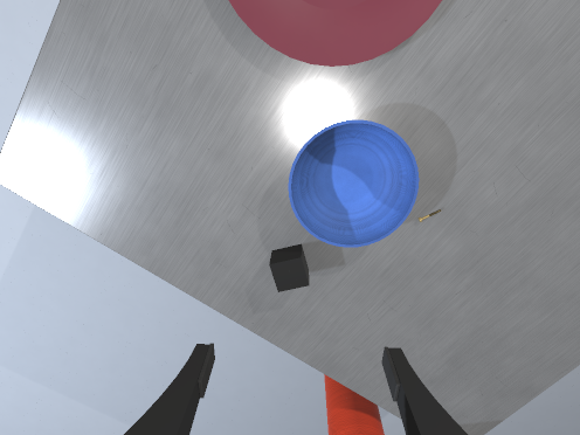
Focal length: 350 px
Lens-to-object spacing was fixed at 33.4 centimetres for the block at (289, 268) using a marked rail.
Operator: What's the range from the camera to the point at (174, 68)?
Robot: 31 centimetres
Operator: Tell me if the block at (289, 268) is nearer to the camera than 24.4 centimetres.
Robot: no
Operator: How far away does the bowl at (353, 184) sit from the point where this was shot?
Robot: 33.3 centimetres
